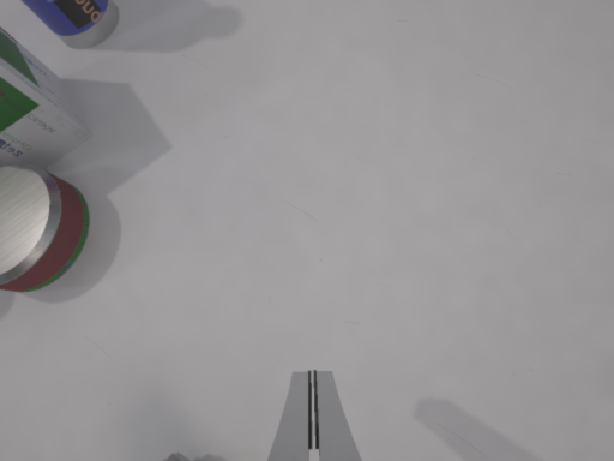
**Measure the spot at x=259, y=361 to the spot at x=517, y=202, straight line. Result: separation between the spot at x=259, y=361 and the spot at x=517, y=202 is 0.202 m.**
0.202 m

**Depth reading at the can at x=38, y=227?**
0.253 m

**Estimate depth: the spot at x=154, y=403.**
0.245 m

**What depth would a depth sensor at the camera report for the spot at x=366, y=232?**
0.256 m

